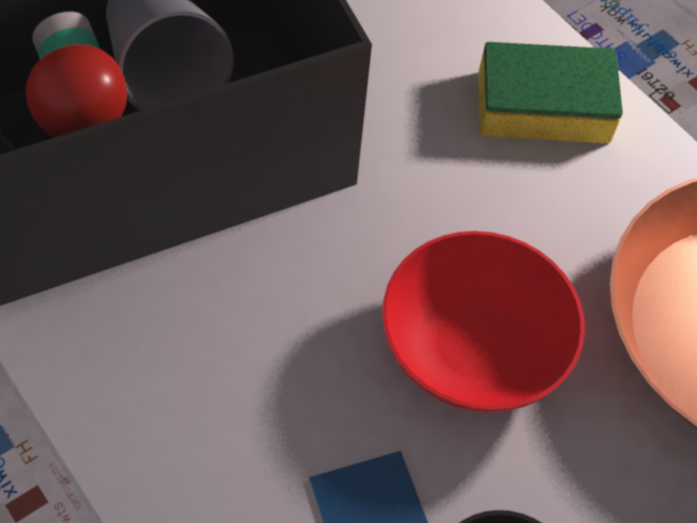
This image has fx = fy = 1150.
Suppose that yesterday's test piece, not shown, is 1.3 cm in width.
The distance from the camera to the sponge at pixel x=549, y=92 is 95.4 cm.
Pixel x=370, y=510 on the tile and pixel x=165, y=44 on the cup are 40.2 cm apart.
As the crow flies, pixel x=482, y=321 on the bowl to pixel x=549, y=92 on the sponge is 20.7 cm.
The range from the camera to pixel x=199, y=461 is 81.5 cm.
